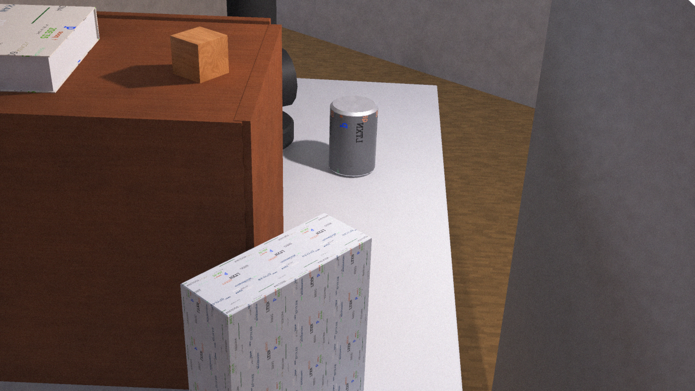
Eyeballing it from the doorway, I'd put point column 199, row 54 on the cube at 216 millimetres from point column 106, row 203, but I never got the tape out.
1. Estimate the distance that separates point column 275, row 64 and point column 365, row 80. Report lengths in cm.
321.5
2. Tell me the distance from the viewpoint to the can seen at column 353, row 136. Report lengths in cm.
124.7
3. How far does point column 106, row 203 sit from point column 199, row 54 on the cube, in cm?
16.3
